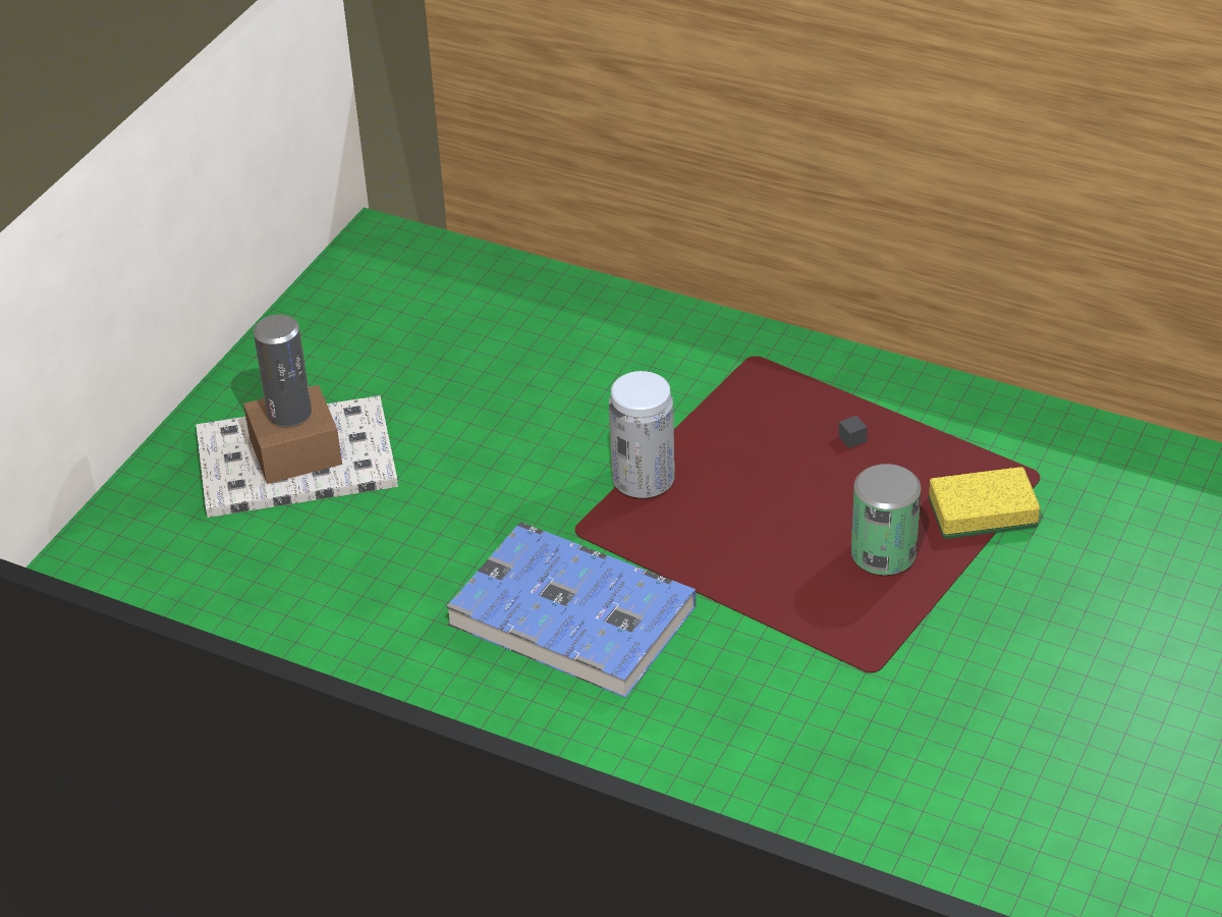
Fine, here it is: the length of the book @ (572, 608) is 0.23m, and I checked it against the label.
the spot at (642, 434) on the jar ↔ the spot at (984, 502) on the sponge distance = 0.39m.
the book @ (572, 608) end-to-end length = 0.23m.
